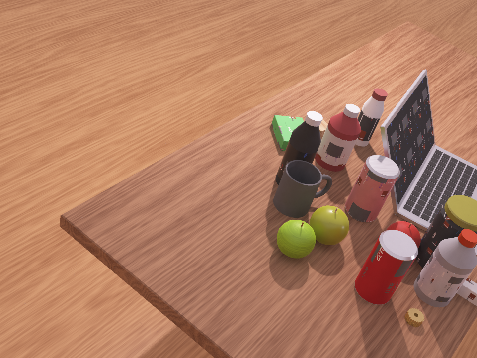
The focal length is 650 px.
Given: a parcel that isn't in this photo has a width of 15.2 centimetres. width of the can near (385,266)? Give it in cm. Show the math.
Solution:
Depth ≈ 106.2 cm
Opposite edges: (368, 257), (403, 277)
Size in the image = √((403 - 368)² + (277 - 257)²) = 40 px
Physical size = depth × size in the image / focal length = 106.2 × 40 / 650 = 6.5 cm
